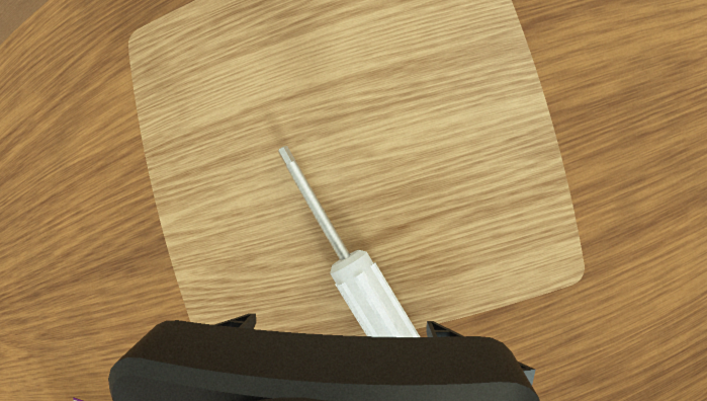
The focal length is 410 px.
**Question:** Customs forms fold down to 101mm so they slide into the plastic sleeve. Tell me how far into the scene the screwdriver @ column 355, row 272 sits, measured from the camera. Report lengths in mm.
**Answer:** 211mm.

